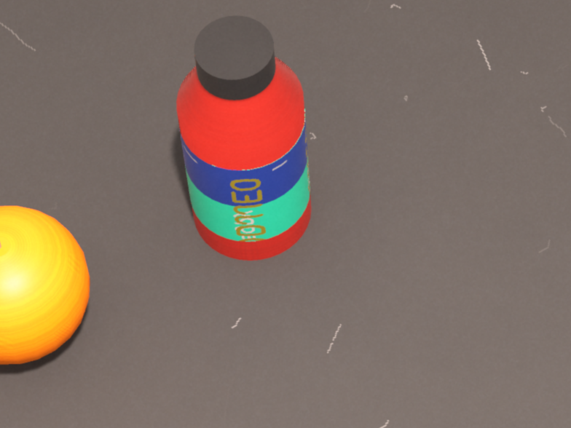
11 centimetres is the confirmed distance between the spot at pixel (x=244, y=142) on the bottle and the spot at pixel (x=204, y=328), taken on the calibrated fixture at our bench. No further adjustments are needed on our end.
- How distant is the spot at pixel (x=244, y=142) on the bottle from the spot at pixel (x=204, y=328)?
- 11 centimetres
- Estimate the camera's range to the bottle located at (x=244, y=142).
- 97.1 centimetres
